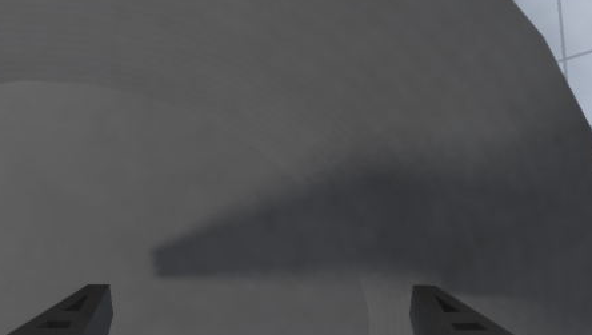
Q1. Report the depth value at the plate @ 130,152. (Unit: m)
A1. 0.141 m

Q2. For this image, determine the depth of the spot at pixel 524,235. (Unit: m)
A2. 0.147 m

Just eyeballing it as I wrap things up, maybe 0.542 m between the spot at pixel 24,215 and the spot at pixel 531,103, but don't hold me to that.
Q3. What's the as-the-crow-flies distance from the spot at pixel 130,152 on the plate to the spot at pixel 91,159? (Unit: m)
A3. 0.009 m

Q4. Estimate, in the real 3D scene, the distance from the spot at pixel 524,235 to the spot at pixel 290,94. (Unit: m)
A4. 0.061 m

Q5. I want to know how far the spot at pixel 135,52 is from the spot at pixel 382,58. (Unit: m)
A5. 0.048 m

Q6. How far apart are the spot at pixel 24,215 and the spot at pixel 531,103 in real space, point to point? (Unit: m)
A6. 0.111 m

